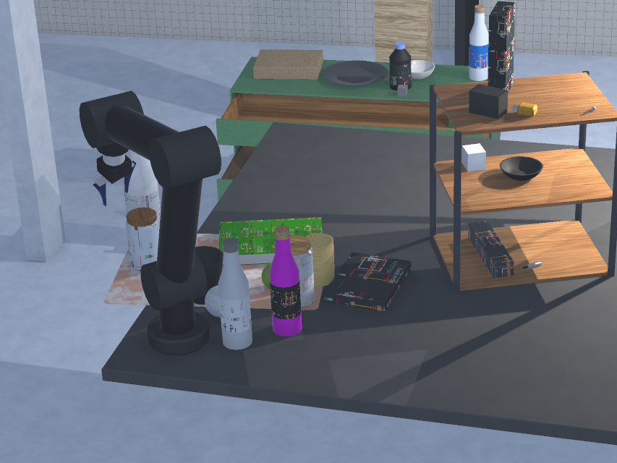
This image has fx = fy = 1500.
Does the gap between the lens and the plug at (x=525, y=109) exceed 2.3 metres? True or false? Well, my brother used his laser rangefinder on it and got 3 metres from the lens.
true
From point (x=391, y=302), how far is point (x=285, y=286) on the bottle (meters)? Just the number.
0.3
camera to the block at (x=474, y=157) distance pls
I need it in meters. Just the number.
3.2
